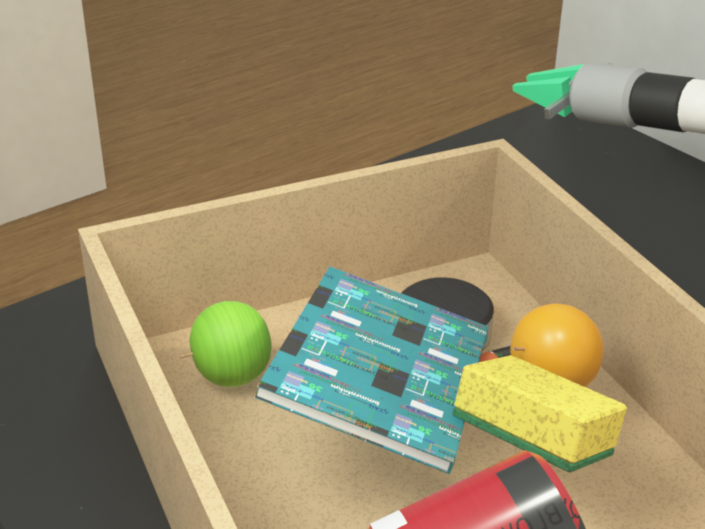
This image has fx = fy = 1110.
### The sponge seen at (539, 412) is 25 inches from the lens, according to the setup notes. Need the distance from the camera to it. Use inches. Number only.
25

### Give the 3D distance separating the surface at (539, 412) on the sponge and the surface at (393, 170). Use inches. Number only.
11.1

